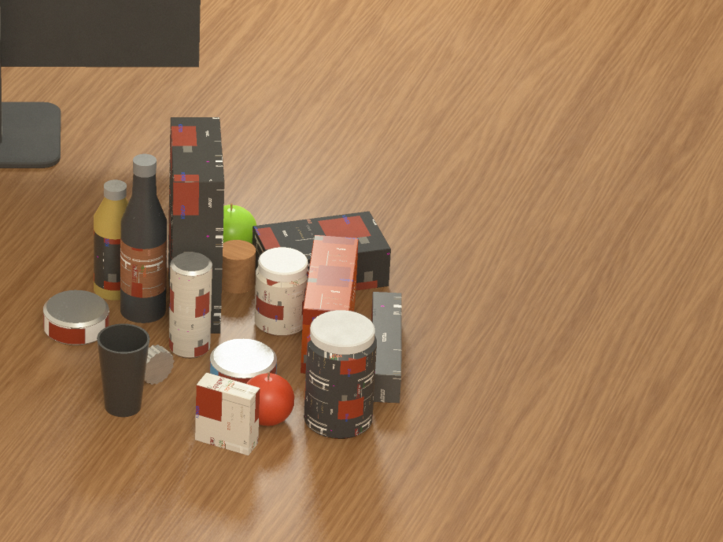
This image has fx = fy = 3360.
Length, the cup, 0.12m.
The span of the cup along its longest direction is 0.12m.
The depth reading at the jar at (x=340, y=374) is 4.26m.
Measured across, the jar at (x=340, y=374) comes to 0.09m.
